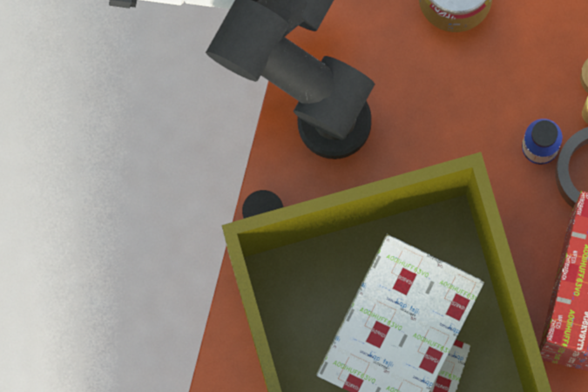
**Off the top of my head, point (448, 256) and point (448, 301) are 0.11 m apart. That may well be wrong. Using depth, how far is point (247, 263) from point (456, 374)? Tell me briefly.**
Roughly 0.29 m in a straight line.

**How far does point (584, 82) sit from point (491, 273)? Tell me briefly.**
Around 0.25 m.

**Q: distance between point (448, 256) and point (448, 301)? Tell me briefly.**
Roughly 0.15 m in a straight line.

